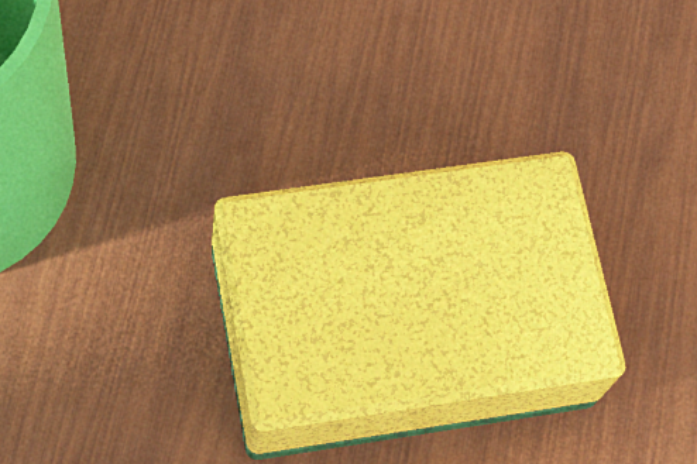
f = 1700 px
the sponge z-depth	0.41 m
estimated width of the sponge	0.065 m
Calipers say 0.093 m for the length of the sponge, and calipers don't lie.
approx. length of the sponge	0.093 m
